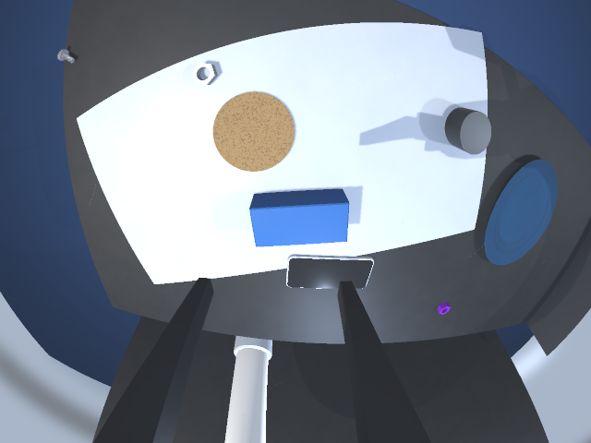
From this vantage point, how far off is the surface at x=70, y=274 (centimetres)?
around 142.2 cm
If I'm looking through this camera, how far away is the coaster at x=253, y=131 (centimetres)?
around 28.3 cm
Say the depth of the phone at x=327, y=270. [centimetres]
around 39.1 cm
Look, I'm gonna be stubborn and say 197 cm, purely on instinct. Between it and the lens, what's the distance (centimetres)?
around 39.1 cm
